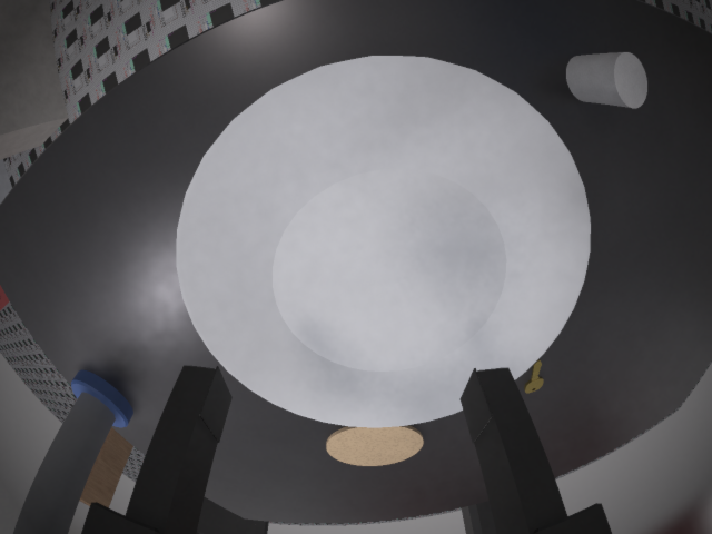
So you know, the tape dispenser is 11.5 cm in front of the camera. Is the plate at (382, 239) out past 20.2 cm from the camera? no
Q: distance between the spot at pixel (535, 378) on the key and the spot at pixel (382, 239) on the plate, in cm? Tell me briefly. They're about 20.4 cm apart.
